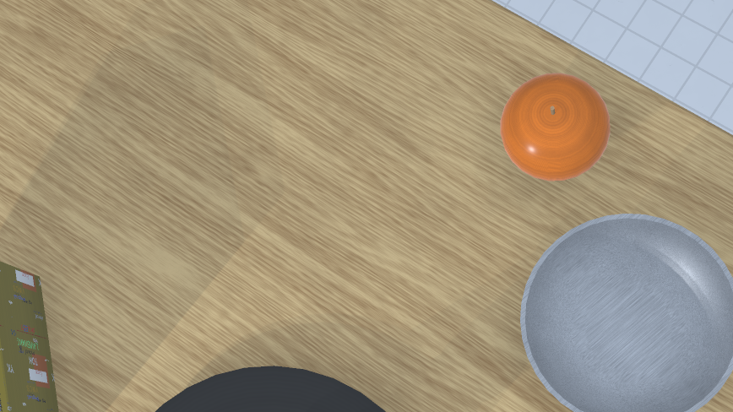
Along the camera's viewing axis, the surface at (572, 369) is 31.3 inches out.
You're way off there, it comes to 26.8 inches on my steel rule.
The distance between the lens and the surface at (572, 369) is 26.8 inches.
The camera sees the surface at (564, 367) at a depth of 26.7 inches.
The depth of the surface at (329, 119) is 29.5 inches.
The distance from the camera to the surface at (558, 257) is 26.6 inches.
